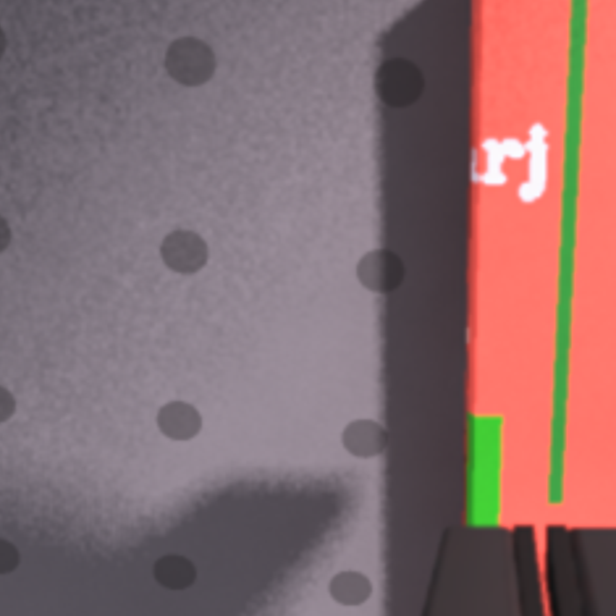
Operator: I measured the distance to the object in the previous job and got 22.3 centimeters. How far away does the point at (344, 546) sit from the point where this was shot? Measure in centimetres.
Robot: roughly 17.8 centimeters
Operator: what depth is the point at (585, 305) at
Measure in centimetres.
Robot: roughly 13.4 centimeters
